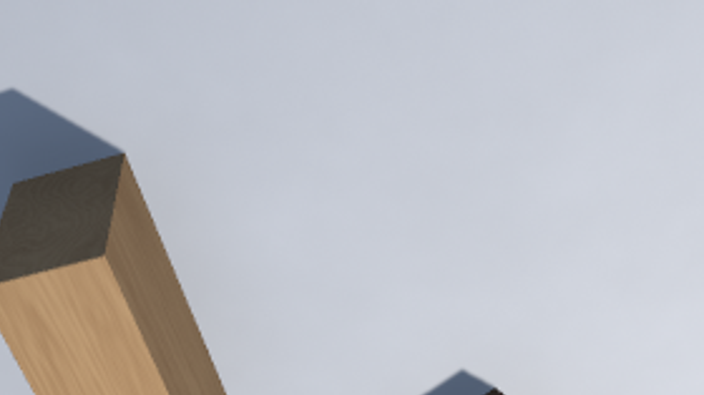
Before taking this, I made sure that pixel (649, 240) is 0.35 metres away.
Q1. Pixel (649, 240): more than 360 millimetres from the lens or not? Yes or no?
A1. No

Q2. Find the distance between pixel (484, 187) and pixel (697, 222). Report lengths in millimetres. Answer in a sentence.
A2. It comes to 68 millimetres.

